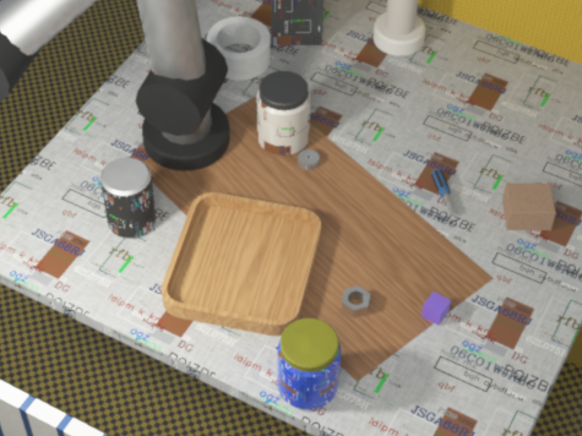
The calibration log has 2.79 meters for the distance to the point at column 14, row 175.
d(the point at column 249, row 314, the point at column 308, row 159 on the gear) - 0.28 meters.
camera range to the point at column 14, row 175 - 2.79 meters.
